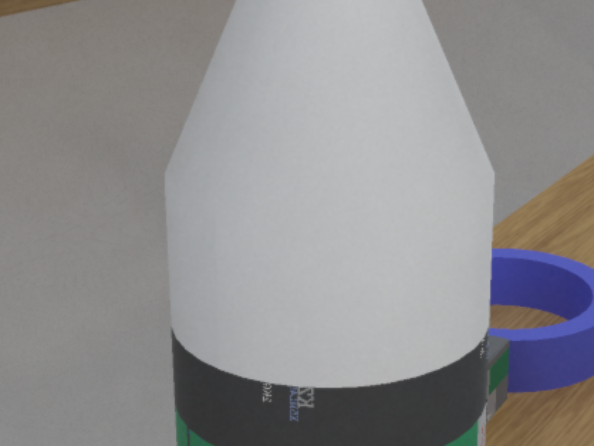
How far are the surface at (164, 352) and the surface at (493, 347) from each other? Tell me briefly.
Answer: Roughly 66.9 inches in a straight line.
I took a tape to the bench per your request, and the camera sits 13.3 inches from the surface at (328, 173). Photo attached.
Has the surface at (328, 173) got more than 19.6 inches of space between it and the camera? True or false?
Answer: false
